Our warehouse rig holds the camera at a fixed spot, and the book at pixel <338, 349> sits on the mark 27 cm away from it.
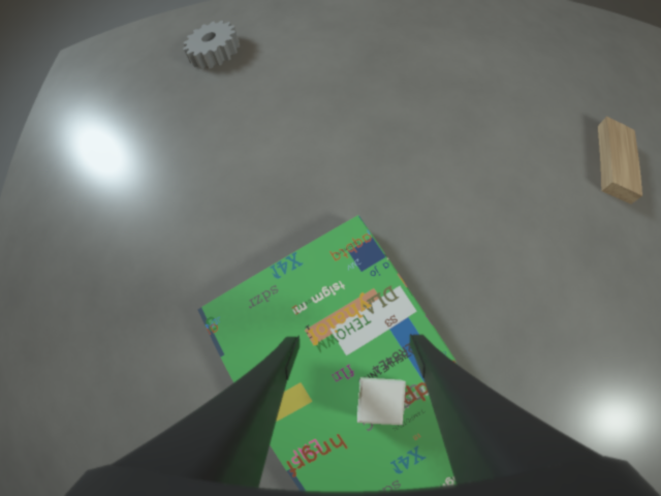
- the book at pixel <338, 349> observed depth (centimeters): 27
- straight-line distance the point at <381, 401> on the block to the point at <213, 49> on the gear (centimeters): 42.1
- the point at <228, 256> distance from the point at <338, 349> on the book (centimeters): 13.3
